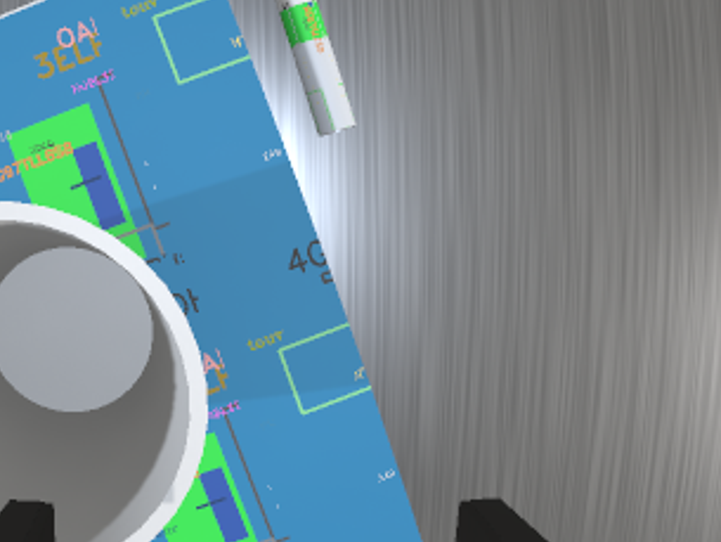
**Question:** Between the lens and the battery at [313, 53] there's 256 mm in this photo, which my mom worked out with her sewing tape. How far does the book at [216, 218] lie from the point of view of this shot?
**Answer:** 249 mm

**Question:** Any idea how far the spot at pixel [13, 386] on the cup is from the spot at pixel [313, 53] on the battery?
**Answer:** 138 mm

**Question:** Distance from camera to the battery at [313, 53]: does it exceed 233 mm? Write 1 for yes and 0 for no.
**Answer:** 1

